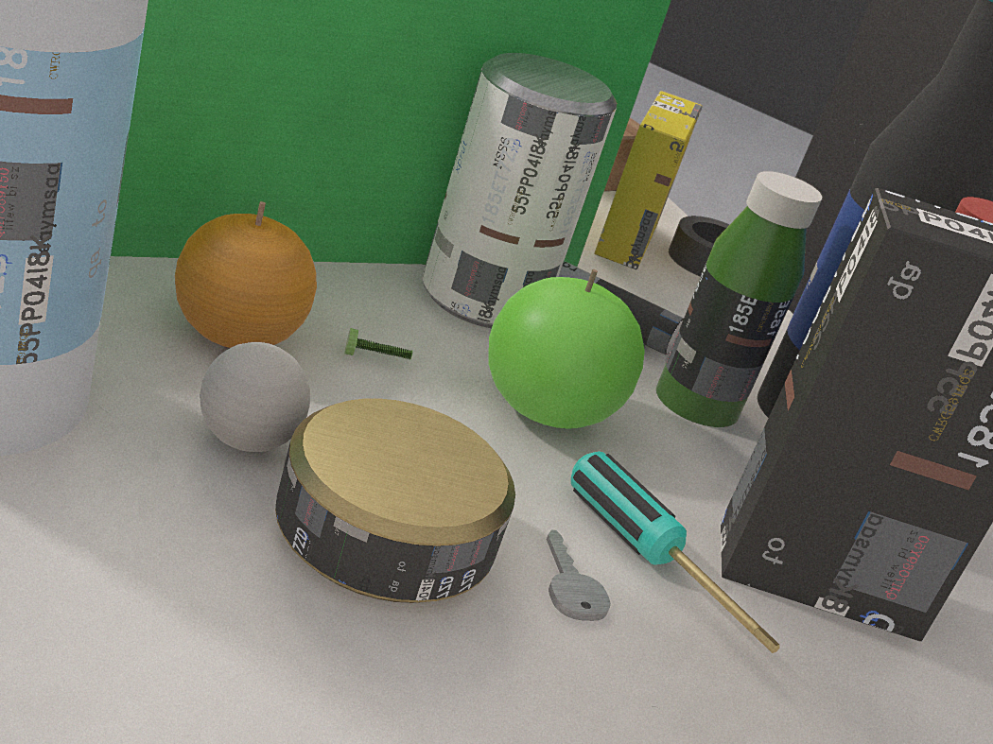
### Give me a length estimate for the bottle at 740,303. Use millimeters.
The overall length of the bottle at 740,303 works out to 122 millimeters.

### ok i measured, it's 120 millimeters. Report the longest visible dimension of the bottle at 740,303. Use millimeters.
The overall length of the bottle at 740,303 works out to 120 millimeters.

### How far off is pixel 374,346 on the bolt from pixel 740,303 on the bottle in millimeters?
The Euclidean distance from pixel 740,303 on the bottle to pixel 374,346 on the bolt measures 163 millimeters.

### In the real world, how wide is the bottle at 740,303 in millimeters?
The width across the bottle at 740,303 works out to 40 millimeters.

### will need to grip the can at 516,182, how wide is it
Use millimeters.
The span of the can at 516,182 from edge to edge is 62 millimeters.

